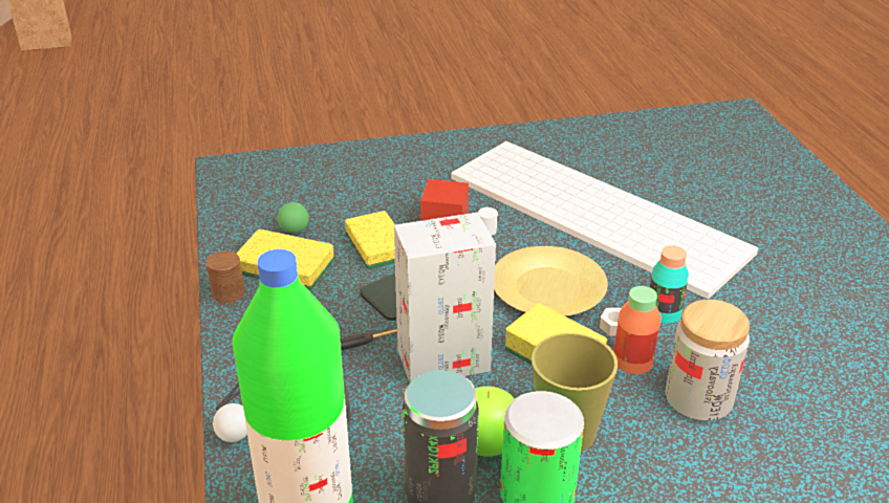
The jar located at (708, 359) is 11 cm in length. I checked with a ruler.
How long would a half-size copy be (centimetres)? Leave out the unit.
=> 5.5
